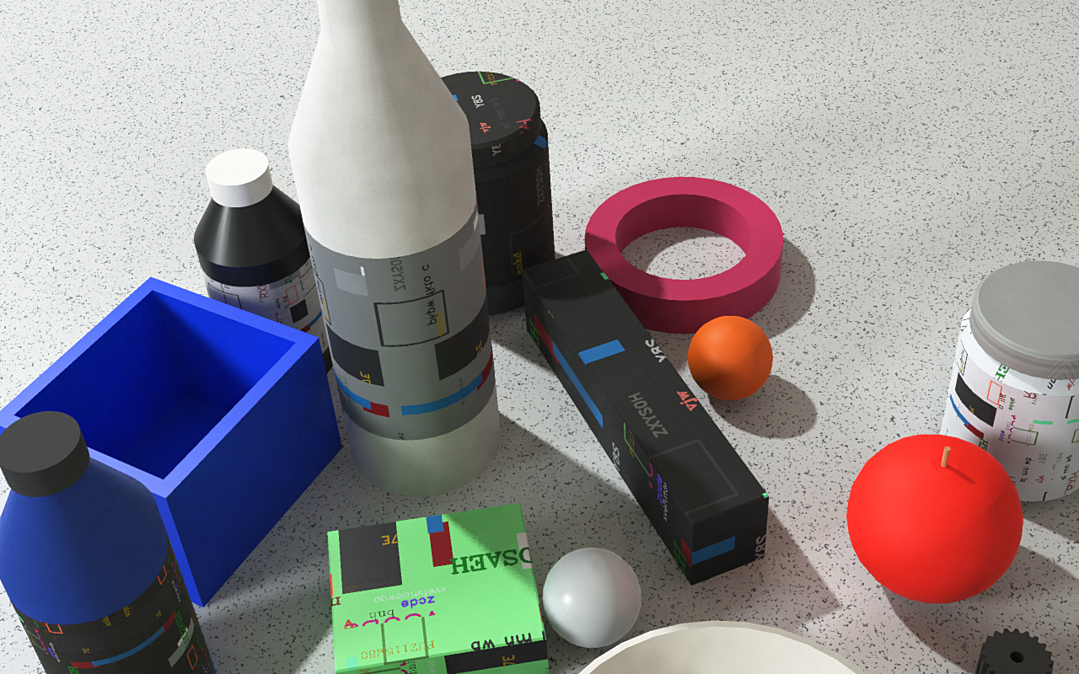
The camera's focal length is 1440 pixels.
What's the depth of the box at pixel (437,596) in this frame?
622 millimetres
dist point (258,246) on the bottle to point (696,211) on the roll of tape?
267 millimetres
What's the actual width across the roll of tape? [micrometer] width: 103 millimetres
103 millimetres
